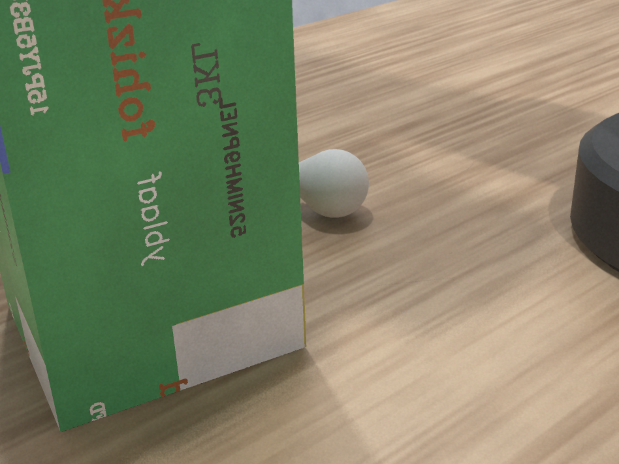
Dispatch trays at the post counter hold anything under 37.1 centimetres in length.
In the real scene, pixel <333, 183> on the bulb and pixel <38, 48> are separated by 15 centimetres, point to point.
